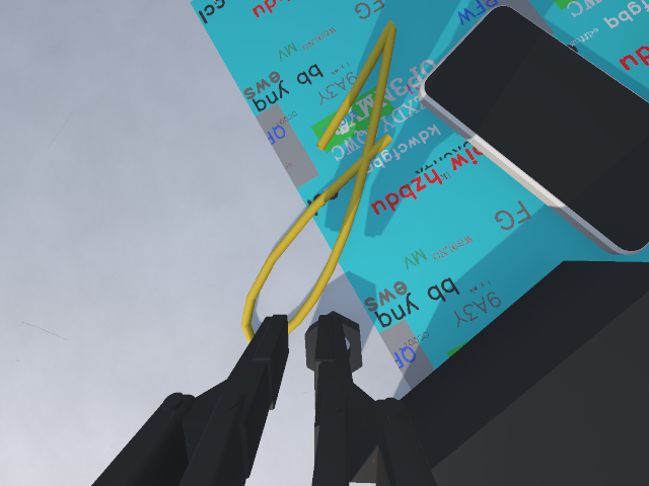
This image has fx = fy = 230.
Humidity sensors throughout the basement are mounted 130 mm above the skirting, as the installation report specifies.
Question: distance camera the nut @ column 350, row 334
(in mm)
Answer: about 130 mm

